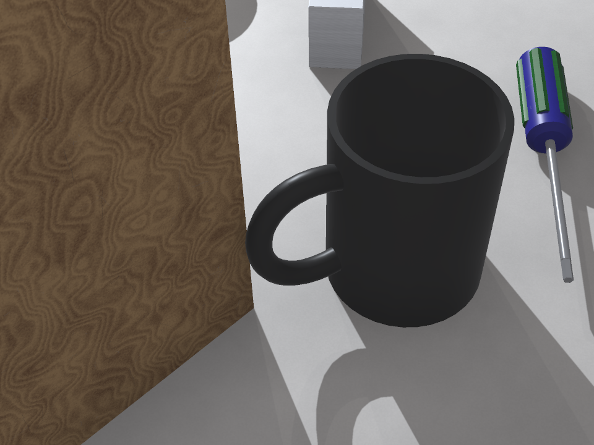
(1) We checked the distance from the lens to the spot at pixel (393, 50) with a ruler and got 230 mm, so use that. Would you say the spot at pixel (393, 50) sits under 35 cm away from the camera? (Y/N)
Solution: Y
